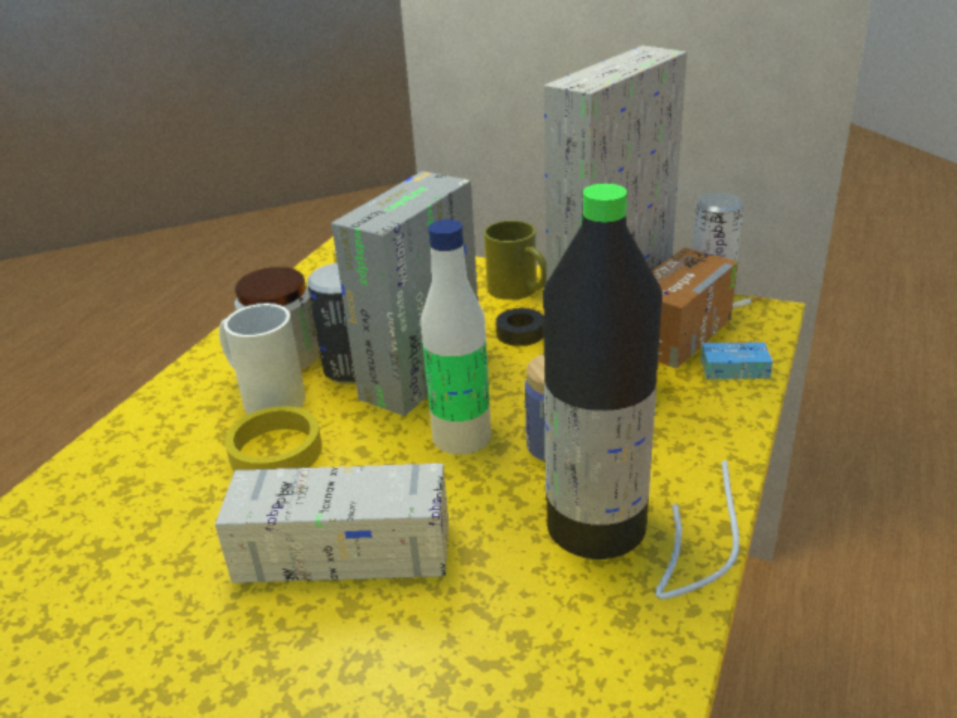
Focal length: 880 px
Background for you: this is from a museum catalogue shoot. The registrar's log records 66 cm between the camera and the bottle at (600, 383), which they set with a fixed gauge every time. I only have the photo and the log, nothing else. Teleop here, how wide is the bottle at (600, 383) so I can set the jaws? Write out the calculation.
Depth ≈ 66.0 cm, as given
Edges: (545, 371), (657, 371)
Size in pixels = 657 - 545 = 112 px
Real size = depth * size in pixels / focal length = 66.0 * 112 / 880 = 8.4 cm
